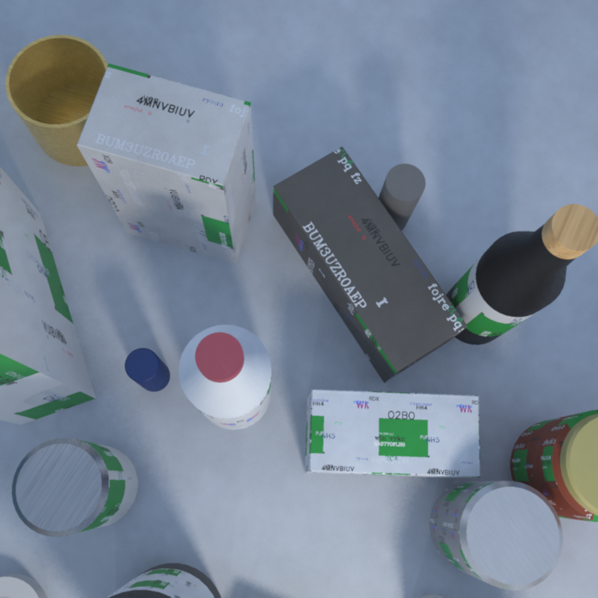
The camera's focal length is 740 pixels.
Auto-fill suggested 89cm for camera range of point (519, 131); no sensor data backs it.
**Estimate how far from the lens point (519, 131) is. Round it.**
Point (519, 131) sits about 71cm away.

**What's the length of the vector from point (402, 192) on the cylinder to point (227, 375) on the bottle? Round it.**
Roughly 24cm.

